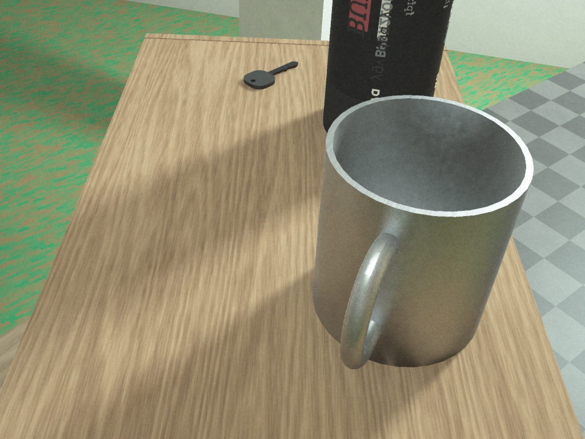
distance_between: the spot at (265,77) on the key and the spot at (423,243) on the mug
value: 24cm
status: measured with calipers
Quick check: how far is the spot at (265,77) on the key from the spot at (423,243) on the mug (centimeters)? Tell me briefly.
Straight line: 24cm.
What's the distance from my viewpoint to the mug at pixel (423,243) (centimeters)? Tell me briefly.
That's 21cm.
